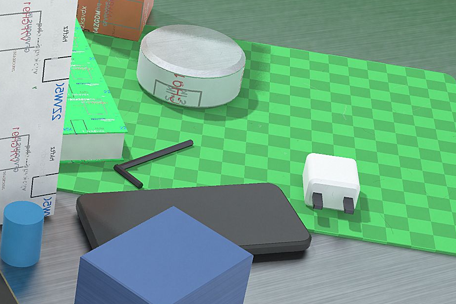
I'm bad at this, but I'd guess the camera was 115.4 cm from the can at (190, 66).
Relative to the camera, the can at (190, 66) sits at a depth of 97.6 cm.
